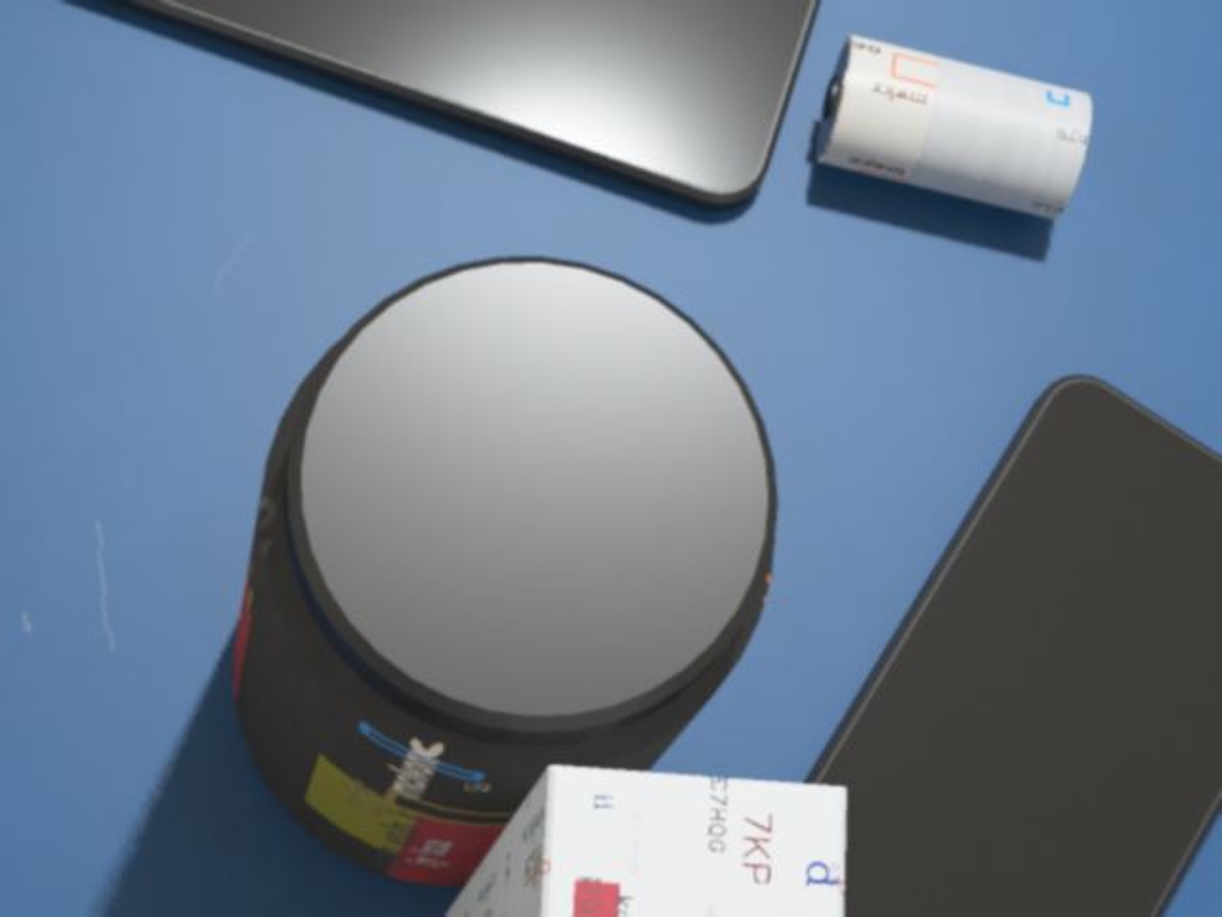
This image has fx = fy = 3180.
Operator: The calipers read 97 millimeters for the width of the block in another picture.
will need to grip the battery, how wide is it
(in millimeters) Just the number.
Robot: 26
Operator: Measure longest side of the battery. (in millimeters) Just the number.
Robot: 53
